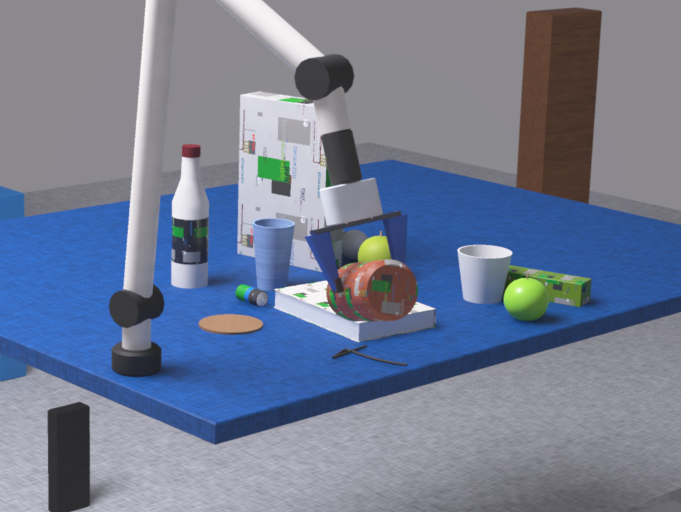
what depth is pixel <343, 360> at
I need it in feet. Roughly 8.3 feet
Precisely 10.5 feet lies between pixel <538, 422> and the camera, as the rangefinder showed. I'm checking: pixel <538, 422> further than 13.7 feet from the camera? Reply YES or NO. NO
